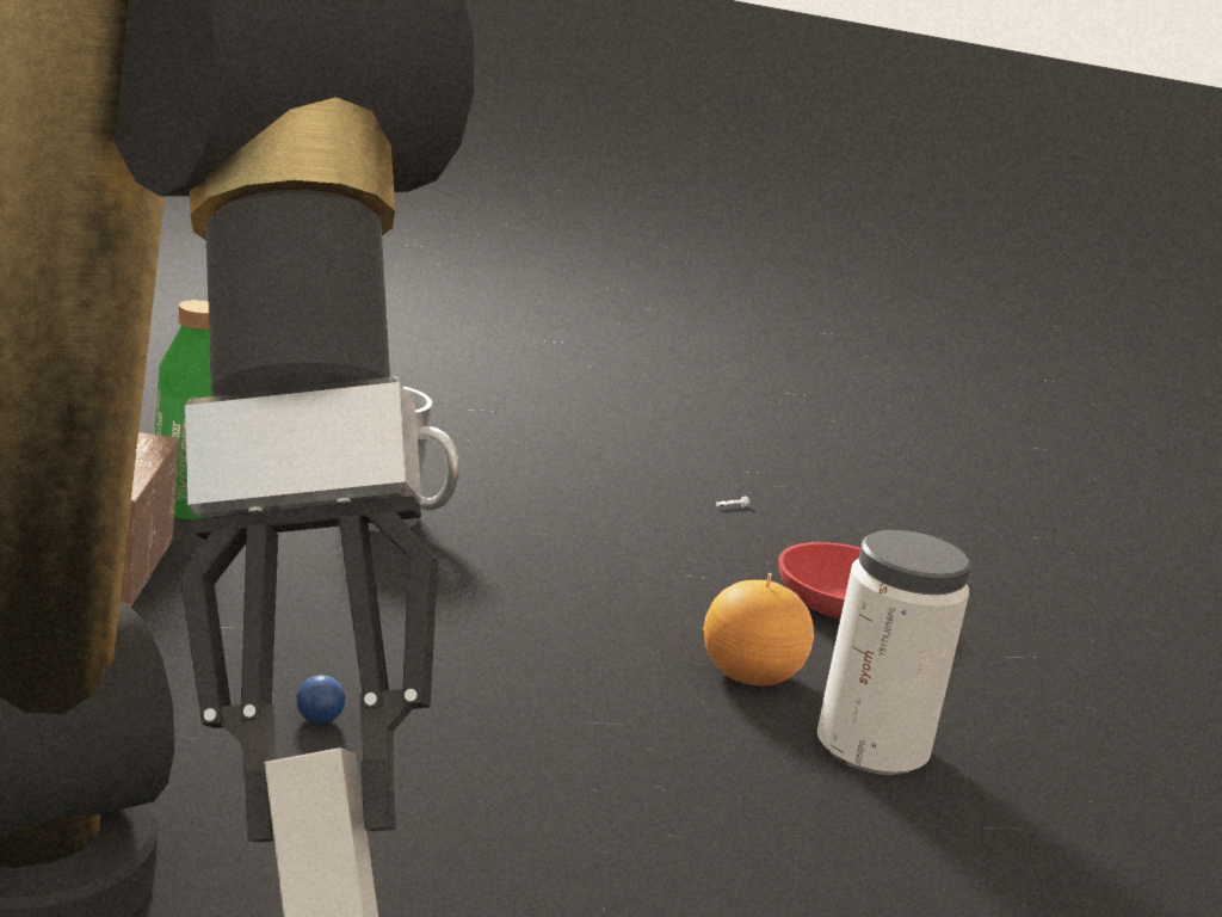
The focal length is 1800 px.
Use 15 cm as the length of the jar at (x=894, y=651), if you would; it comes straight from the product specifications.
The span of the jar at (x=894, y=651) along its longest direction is 15 cm.
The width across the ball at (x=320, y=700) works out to 3 cm.
